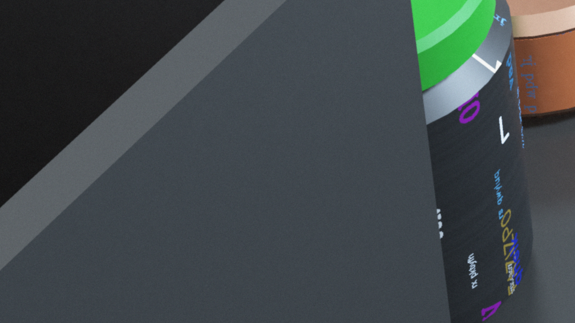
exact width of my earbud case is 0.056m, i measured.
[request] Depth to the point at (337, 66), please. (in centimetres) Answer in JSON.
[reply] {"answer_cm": 64.3}
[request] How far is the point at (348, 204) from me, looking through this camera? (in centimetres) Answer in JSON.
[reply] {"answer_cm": 66.4}
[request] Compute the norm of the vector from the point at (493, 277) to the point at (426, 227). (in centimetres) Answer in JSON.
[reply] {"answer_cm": 8.9}
